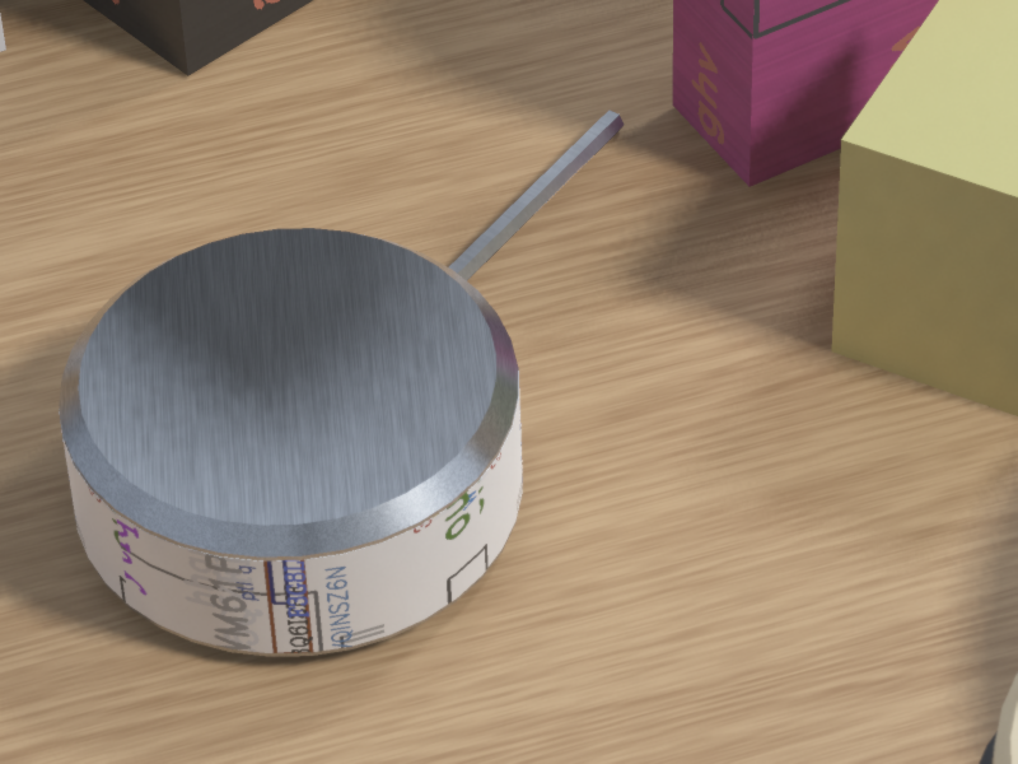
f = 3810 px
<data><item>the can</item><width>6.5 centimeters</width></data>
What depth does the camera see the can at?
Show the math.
Physical size ≈ 6.5 cm (as stated)
Edge pixels: (69, 474), (520, 409)
Apparent size = √((520 − 69)² + (474 − 409)²) = 456 px
Distance from the camera = focal length × physical size / apparent size = 3810 × 6.5 / 456 = 54.3 cm
